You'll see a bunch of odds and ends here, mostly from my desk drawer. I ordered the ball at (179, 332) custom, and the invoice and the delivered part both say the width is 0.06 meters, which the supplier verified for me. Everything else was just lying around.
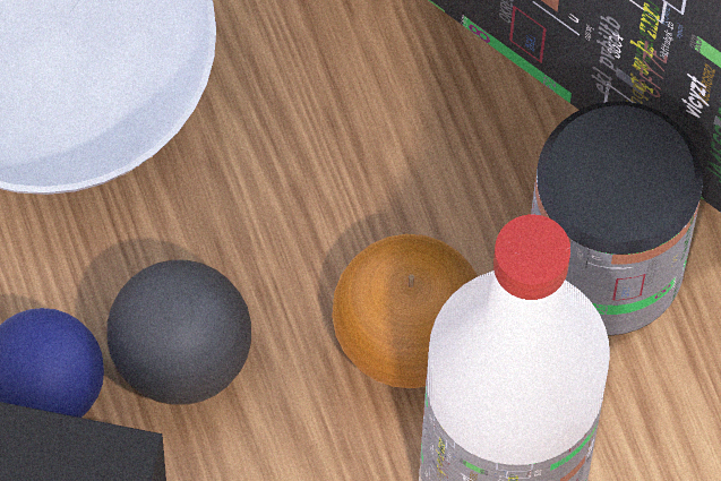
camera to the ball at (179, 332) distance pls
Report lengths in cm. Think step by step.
True size ≈ 6.0 cm (from the question)
Endpoints: (106, 332), (250, 332)
Size in the image = 250 − 106 = 144 px
Focal length ≈ 4470 px
Depth = focal length × true size ÷ size in the image = 4470 × 6.0 ÷ 144 = 186.2 cm
